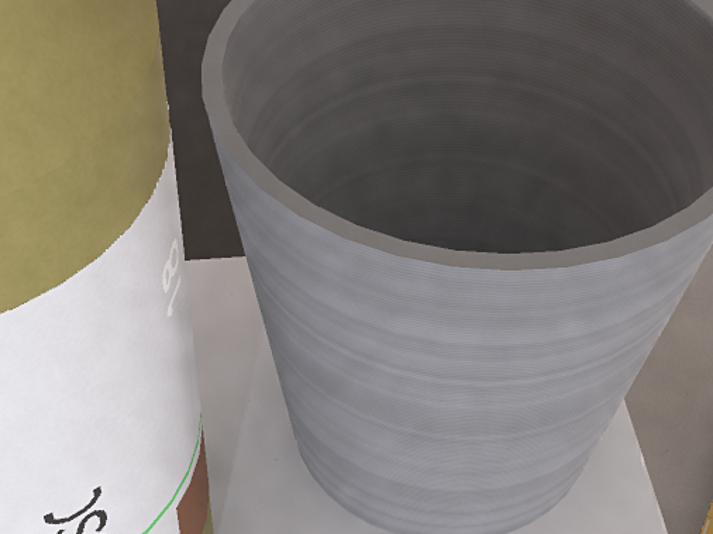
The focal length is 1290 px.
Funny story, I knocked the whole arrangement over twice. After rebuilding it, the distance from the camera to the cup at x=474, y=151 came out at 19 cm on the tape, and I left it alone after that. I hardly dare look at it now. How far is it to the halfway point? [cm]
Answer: 9.5 cm
